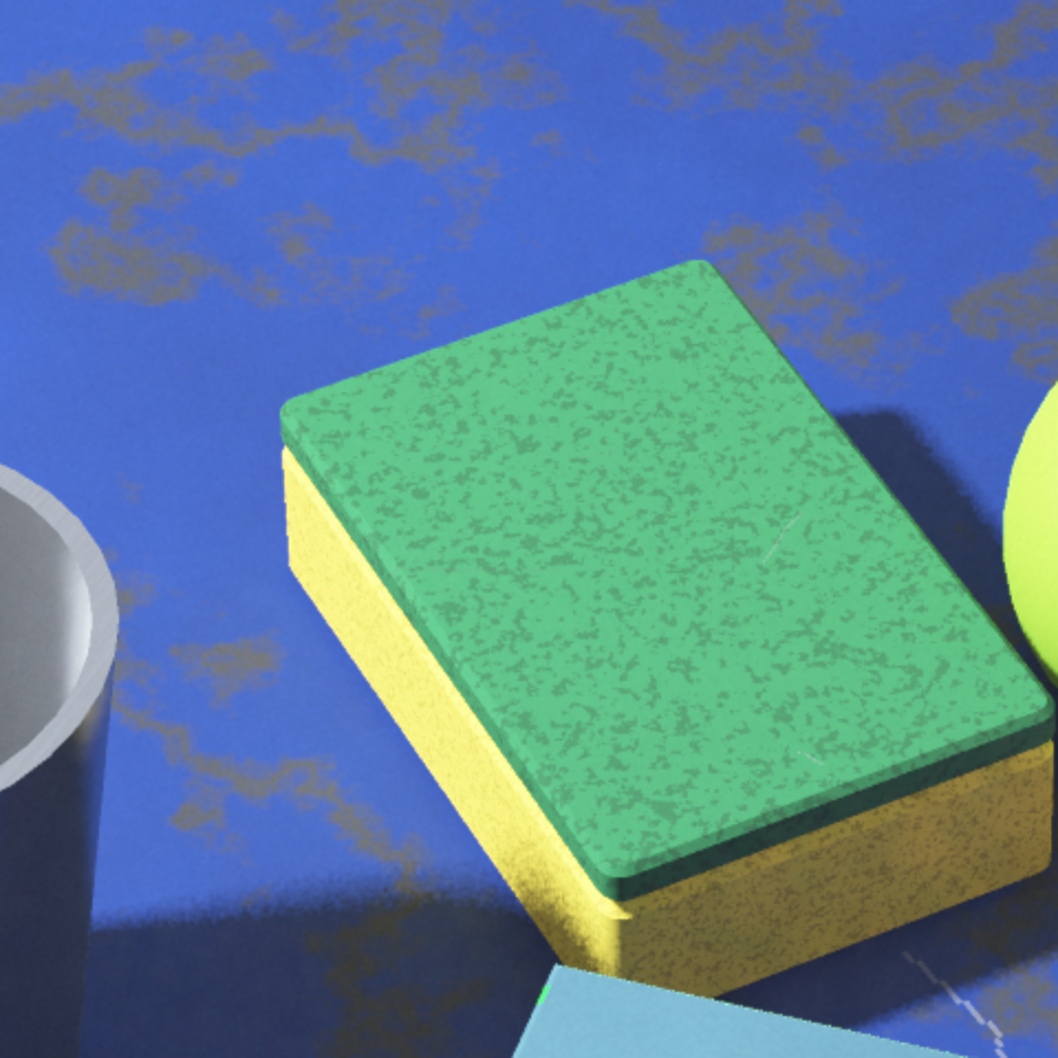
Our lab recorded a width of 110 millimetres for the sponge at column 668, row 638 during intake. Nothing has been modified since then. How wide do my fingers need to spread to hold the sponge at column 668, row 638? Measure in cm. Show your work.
True size: about 11.0 cm (given)
There's nothing to calculate: the width is 11.0 cm.
